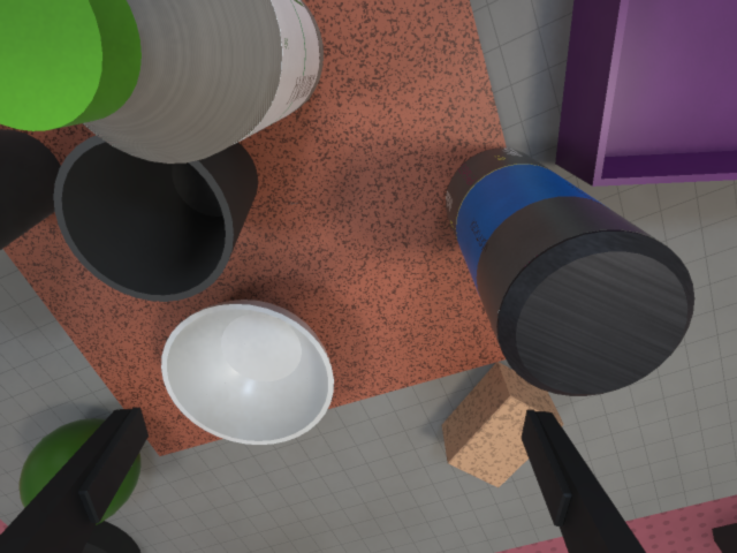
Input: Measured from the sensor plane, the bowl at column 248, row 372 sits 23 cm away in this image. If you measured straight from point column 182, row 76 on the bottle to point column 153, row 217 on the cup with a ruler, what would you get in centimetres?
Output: Straight line: 11 cm.
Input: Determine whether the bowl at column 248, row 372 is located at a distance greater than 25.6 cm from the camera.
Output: no
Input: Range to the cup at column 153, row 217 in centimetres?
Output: 17.5 cm from the camera.
